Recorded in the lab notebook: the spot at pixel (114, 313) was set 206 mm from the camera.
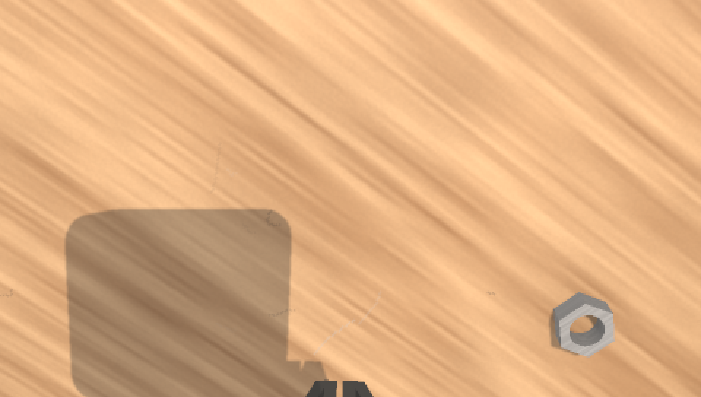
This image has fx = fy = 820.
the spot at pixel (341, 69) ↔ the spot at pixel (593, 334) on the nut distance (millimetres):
90
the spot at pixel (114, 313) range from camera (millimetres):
206
